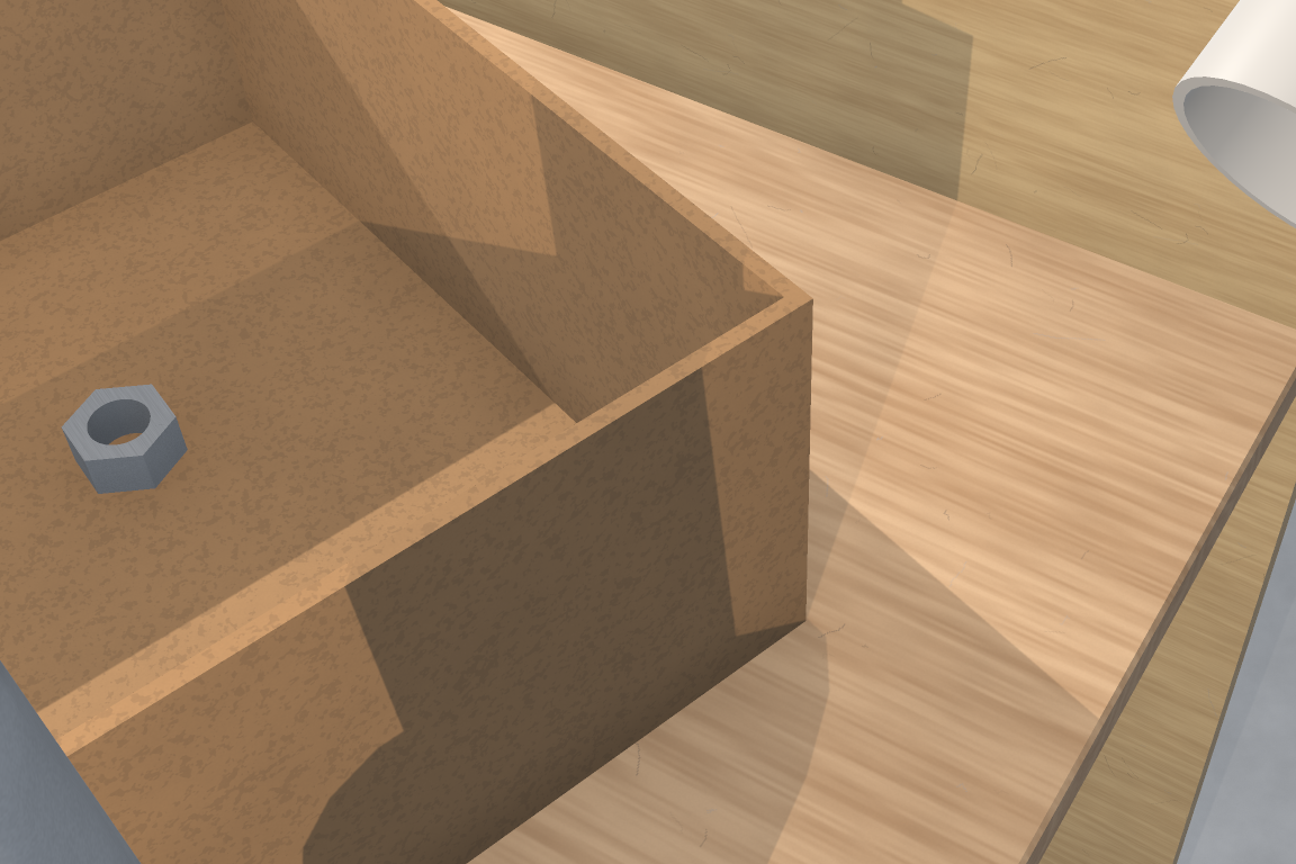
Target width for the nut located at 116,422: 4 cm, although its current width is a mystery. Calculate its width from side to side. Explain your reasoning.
Depth ~ 73.6 cm
Edges: (81, 468), (169, 409)
Size in the image = sqrt((169 - 81)**2 + (468 - 409)**2) = 106 px
Focal length ~ 1870 px
Actual size = depth * size in the image / focal length = 73.6 * 106 / 1870 = 4.2 cm
